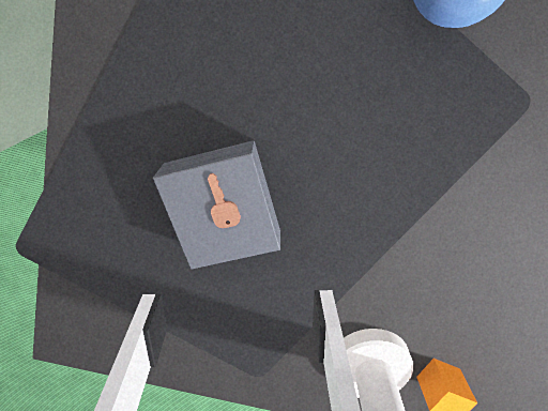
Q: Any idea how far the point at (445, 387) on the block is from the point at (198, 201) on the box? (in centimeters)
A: 33.3 centimeters.
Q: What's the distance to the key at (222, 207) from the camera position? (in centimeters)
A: 34.3 centimeters.
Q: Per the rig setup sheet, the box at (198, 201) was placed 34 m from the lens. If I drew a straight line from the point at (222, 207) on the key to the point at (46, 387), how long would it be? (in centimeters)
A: 180.7 centimeters.
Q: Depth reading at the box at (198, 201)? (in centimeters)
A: About 34.5 centimeters, going by the photo. Is 34 m a typo?
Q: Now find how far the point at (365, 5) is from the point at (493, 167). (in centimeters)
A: 18.7 centimeters.
